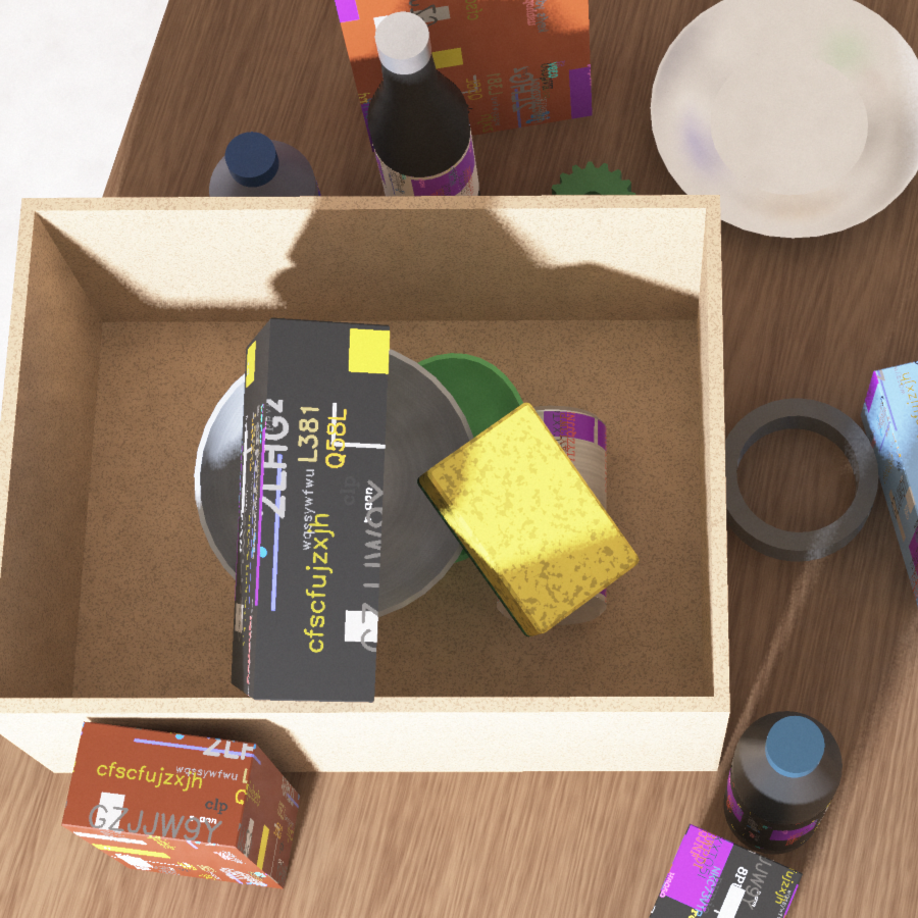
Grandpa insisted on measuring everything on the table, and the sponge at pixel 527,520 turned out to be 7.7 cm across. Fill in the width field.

7.7 cm

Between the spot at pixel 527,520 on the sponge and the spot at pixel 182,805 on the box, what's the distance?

24.4 cm

